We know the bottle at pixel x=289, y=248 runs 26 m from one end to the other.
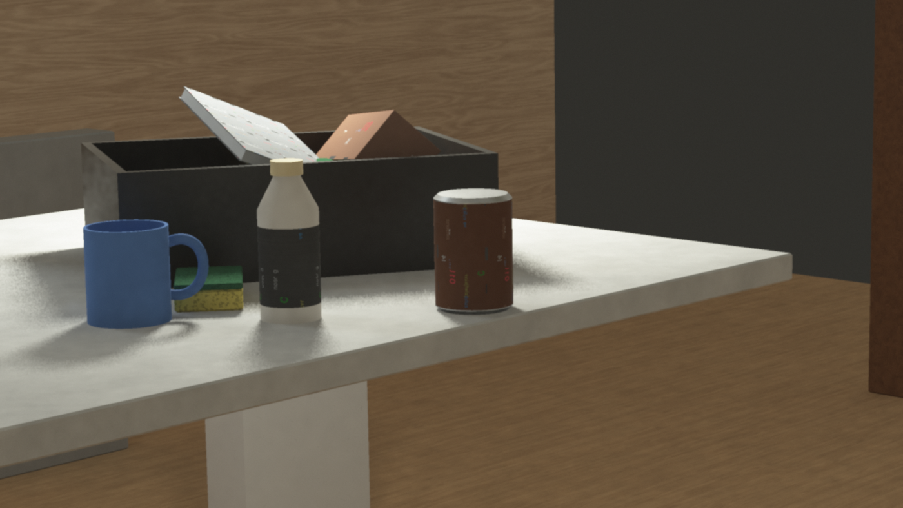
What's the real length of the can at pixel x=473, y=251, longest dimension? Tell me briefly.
About 0.12 m, I think.

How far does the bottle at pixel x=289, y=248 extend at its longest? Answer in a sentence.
That 26 m doesn't fit this picture. I'd estimate 0.15 m.

